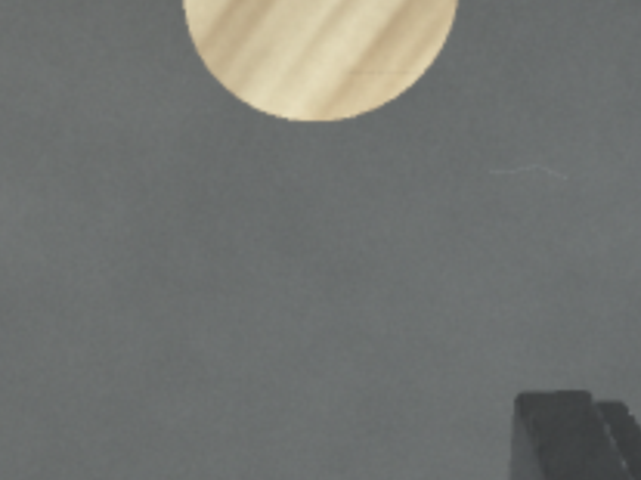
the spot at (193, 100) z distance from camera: 0.238 m.
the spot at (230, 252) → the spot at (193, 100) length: 0.028 m.
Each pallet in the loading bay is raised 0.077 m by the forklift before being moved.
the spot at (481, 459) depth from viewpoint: 0.274 m.
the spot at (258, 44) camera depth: 0.168 m.
